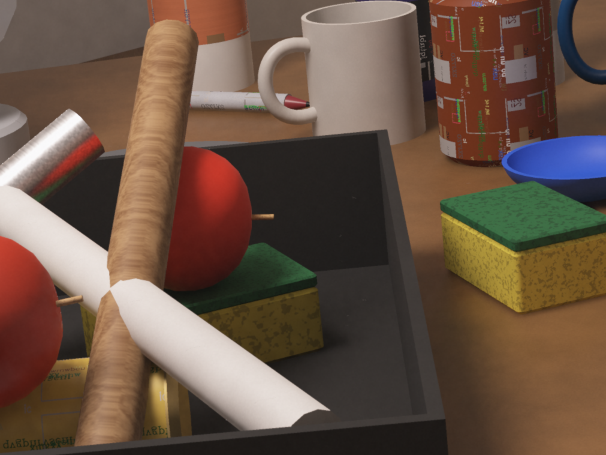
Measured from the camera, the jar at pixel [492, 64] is 1118 mm away.
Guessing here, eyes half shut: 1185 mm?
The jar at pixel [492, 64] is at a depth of 1118 mm.
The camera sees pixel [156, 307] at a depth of 713 mm.
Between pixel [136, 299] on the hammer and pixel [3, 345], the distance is 70 mm.
